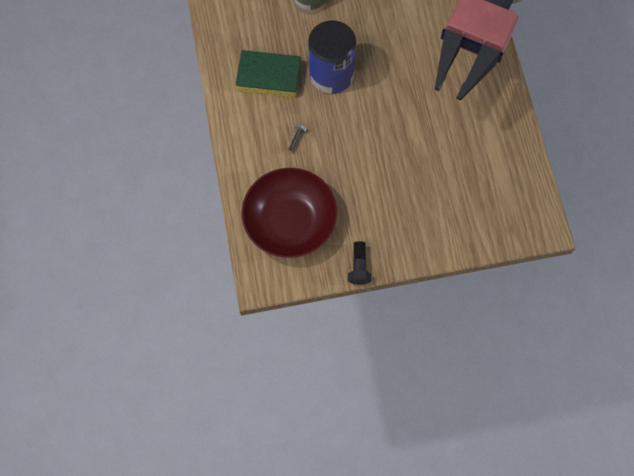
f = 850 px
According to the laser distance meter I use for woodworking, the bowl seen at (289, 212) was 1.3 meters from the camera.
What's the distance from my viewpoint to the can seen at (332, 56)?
roughly 1.27 meters
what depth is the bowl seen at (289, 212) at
1.3 meters
